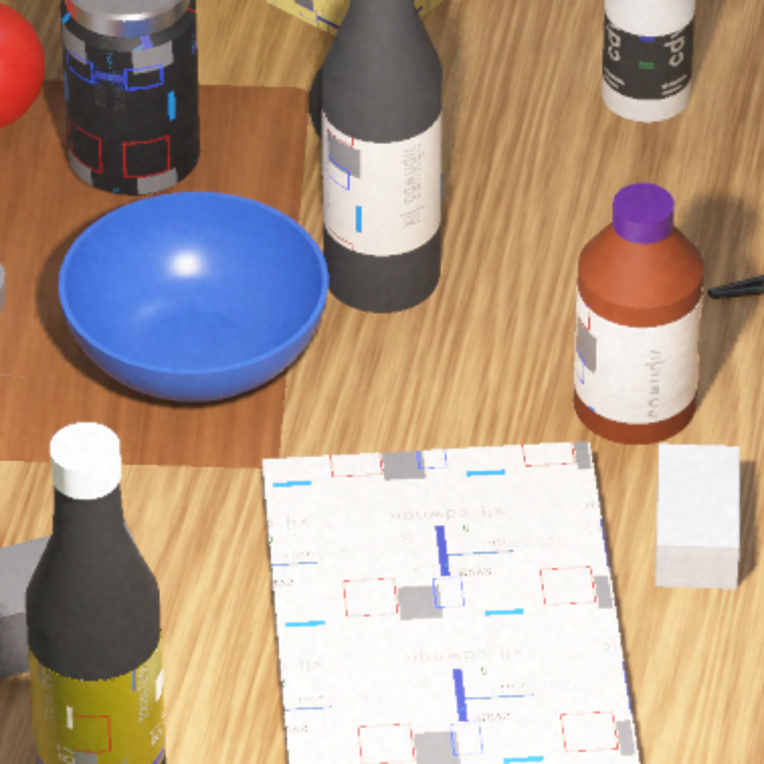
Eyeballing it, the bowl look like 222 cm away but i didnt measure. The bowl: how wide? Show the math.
Depth ≈ 265.8 cm
Edge pixels: (61, 297), (326, 297)
Span in pixels = 326 − 61 = 265 px
Focal length ≈ 5280 px
Actual span = depth × span in pixels / focal length = 265.8 × 265 / 5280 = 13.3 cm
